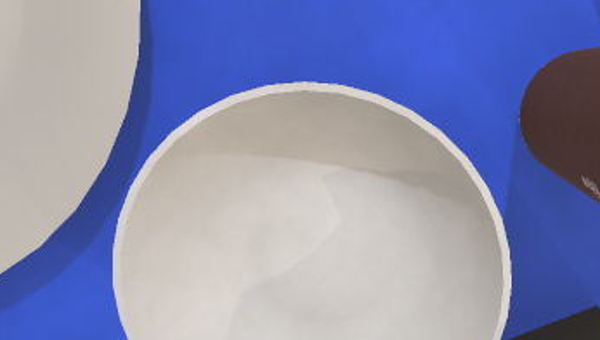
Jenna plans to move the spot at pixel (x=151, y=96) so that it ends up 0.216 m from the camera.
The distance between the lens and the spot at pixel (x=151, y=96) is 0.274 m.
